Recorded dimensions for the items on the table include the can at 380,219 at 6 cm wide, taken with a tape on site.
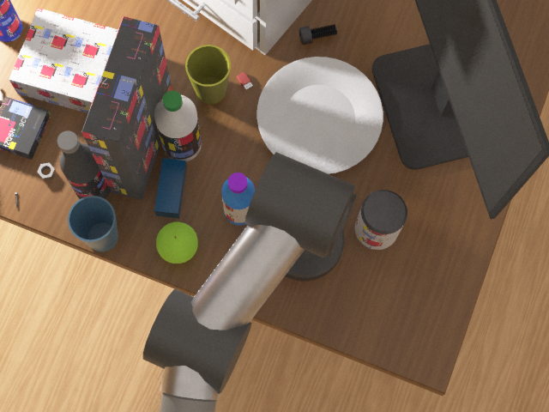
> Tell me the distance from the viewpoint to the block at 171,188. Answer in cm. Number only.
137
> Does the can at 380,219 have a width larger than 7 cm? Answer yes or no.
No
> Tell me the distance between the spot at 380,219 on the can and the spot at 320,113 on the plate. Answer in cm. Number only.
22
